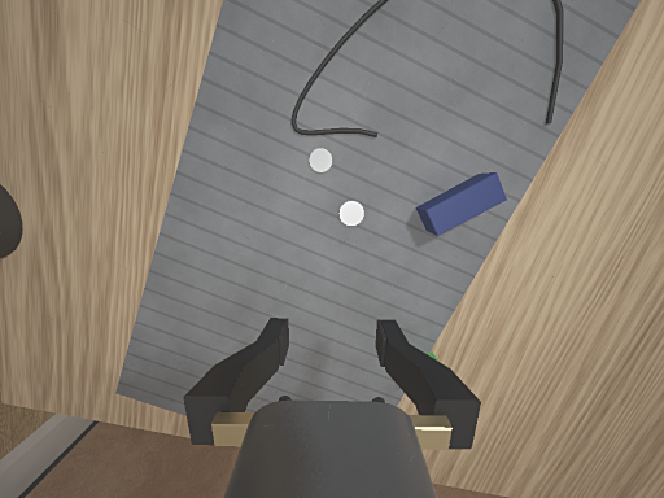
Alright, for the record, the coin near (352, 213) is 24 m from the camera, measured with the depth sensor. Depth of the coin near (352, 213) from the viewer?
It looks closer to 24cm, so I'd double-check that 24 m.

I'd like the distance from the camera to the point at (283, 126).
22cm.

